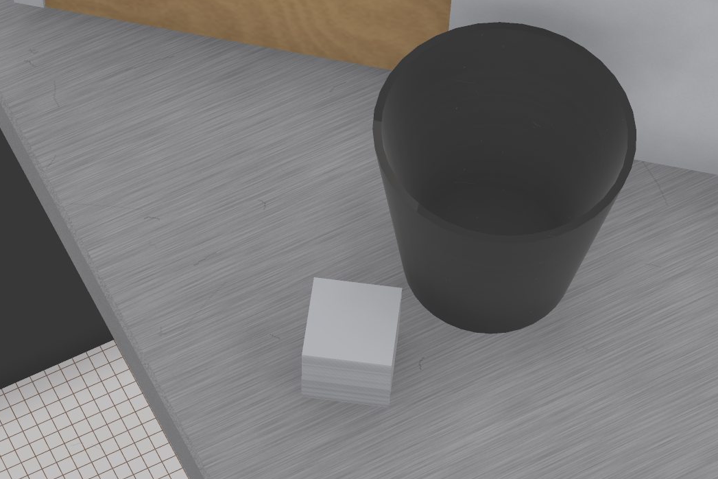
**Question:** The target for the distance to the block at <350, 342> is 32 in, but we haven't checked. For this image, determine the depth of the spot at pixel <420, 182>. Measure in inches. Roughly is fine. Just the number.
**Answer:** 38

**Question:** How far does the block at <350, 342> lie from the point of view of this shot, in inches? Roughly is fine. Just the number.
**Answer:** 36

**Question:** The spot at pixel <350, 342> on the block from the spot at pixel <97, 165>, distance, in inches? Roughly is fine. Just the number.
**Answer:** 5

